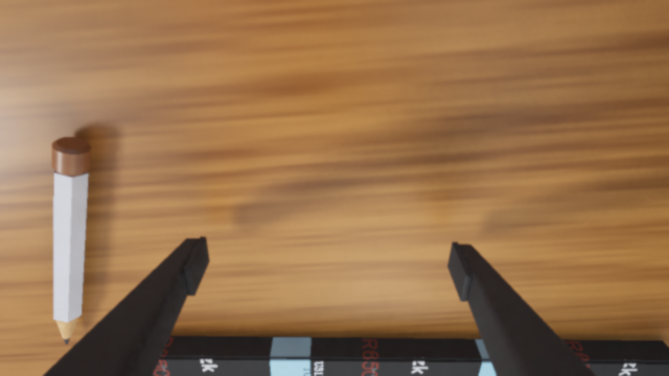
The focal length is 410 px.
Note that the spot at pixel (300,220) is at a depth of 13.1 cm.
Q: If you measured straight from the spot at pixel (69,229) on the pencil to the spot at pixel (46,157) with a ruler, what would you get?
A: 2.2 cm.
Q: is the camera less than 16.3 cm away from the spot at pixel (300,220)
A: Yep.
